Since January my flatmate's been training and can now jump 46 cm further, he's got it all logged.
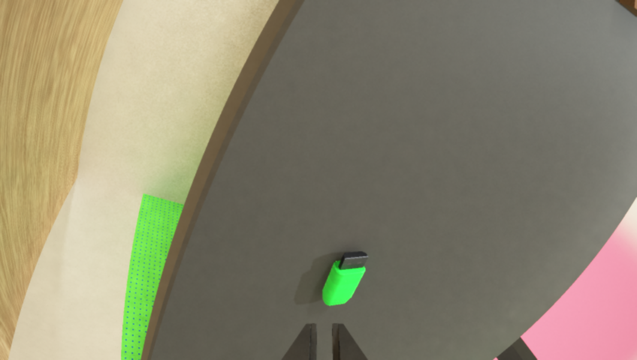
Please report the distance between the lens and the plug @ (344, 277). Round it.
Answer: approx. 15 cm
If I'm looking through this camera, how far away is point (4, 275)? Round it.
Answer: approx. 35 cm
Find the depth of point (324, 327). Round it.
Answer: approx. 20 cm
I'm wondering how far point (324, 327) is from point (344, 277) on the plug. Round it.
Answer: approx. 7 cm
